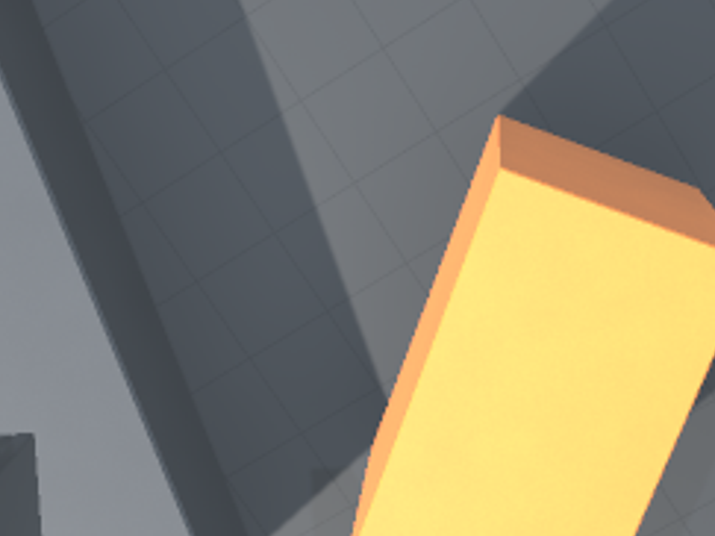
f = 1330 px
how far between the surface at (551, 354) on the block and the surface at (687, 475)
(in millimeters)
95 mm

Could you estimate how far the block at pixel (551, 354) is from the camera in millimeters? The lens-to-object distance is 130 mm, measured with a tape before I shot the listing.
130 mm

